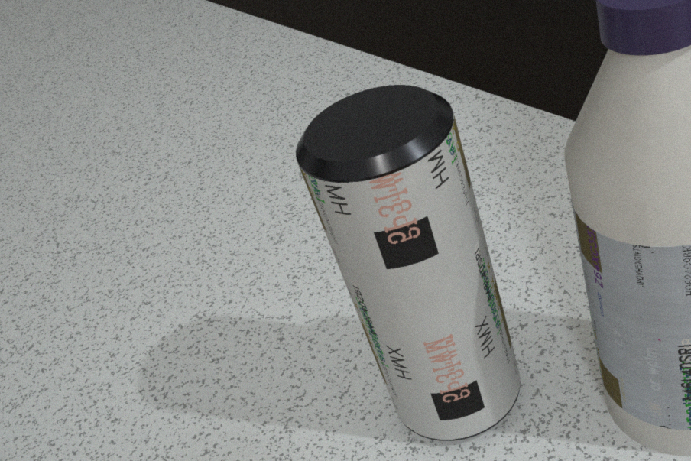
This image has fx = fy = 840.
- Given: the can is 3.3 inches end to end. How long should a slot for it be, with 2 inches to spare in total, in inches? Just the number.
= 5.3
